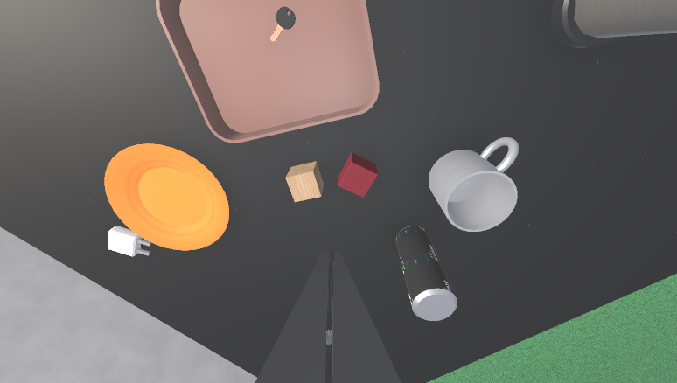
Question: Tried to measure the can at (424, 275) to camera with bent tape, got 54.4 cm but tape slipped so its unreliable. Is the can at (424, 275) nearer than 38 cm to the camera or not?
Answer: yep

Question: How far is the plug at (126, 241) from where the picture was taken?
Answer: 43.5 cm

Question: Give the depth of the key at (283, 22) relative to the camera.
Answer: 29.6 cm

